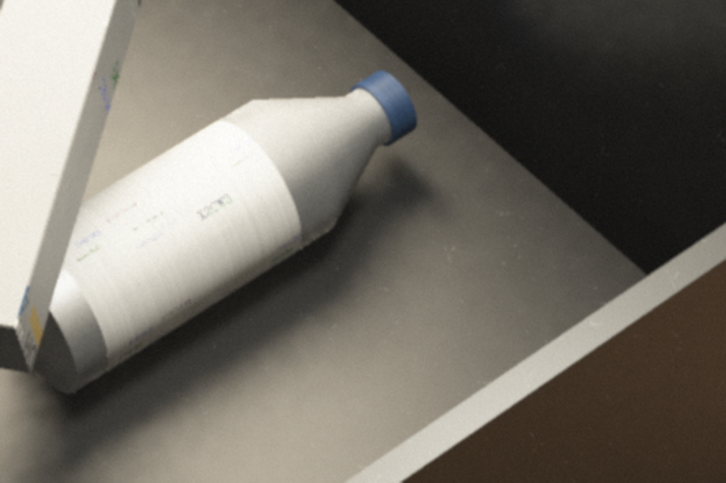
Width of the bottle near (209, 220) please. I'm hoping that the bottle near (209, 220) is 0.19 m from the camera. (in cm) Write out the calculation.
Depth ≈ 132.1 cm
Endpoints: (169, 149), (250, 278)
Span in pixels = √((250 - 169)² + (278 - 149)²) = 152 px
Focal length ≈ 3200 px
True span = depth · span in pixels / focal length = 132.1 · 152 / 3200 = 6.3 cm
